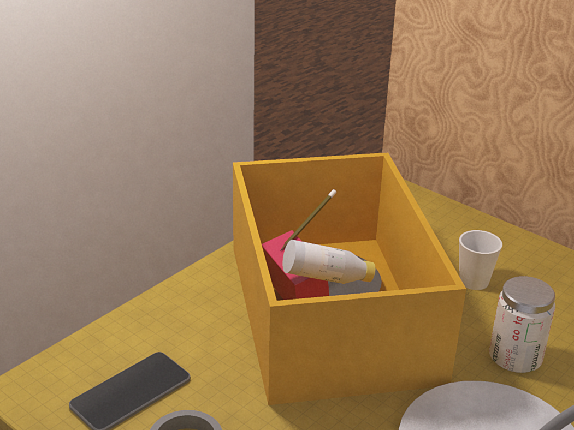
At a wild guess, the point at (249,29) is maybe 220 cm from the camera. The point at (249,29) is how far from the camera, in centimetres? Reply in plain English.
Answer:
Relative to the camera, the point at (249,29) sits at a depth of 186.9 cm.
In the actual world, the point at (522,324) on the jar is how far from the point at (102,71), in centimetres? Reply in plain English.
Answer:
Taking depth into account, the point at (522,324) on the jar and the point at (102,71) are 86.2 cm apart.
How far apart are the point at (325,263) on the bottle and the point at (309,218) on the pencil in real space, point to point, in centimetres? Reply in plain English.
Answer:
The direct distance between the point at (325,263) on the bottle and the point at (309,218) on the pencil works out to 13.7 cm.
